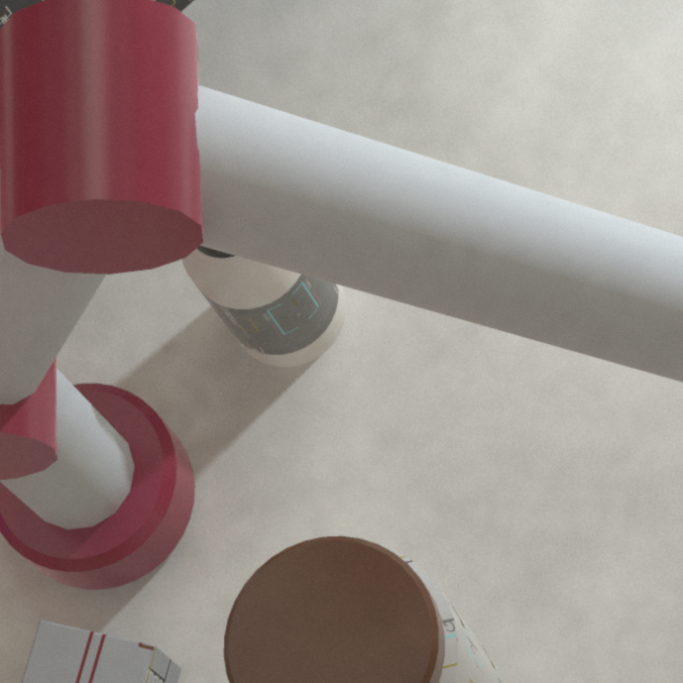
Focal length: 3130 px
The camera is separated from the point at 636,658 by 114.3 centimeters.
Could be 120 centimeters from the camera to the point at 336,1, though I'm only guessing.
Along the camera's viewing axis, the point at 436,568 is 117 centimeters out.
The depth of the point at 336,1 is 125.5 centimeters.
